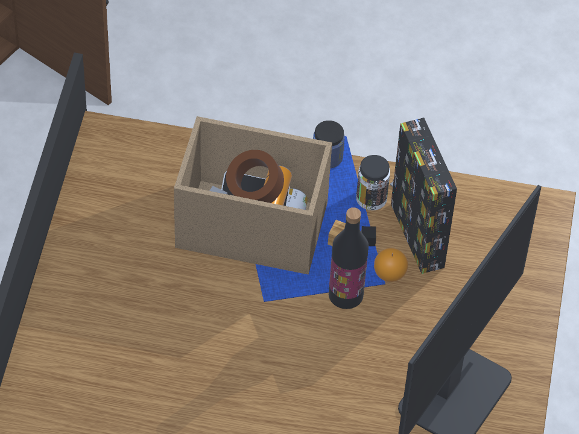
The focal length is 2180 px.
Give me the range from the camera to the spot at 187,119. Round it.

Approx. 5.9 metres.

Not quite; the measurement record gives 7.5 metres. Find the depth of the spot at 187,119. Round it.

7.5 metres.

